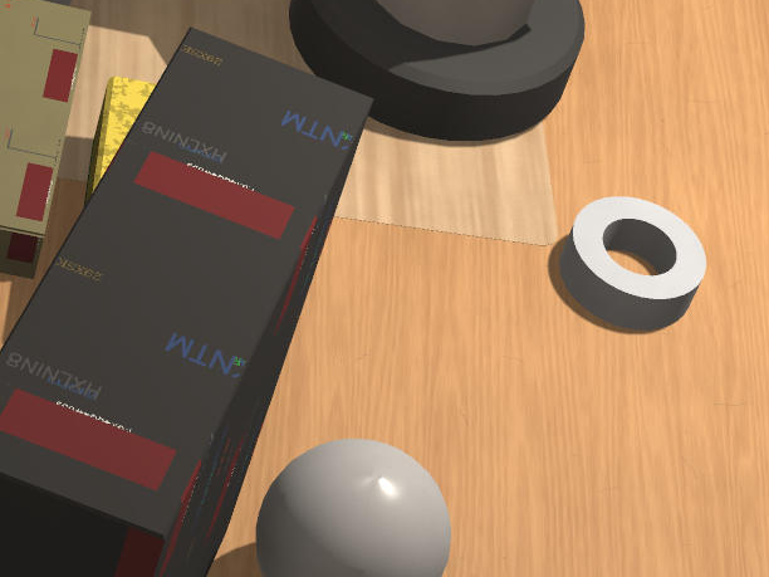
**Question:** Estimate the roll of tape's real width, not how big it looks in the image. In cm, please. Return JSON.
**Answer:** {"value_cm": 5.6}

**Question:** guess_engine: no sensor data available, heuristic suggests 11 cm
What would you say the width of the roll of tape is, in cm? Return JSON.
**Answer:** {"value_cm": 5.6}

